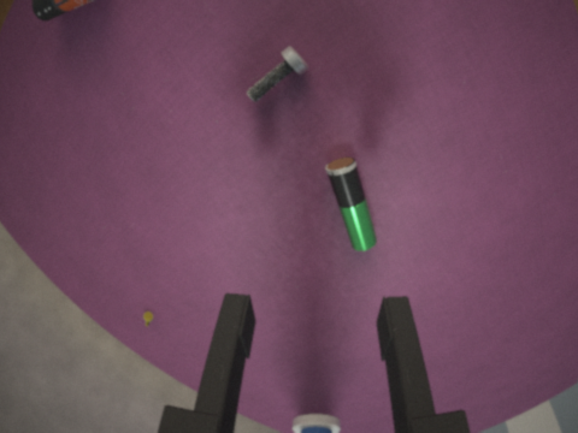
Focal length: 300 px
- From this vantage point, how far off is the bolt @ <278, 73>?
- Roughly 16.7 centimeters.
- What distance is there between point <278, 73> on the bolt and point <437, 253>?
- About 19.9 centimeters.
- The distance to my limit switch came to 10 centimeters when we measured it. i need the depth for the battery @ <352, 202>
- It's 19.9 centimeters away.
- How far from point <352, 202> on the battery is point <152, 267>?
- Roughly 21.3 centimeters.
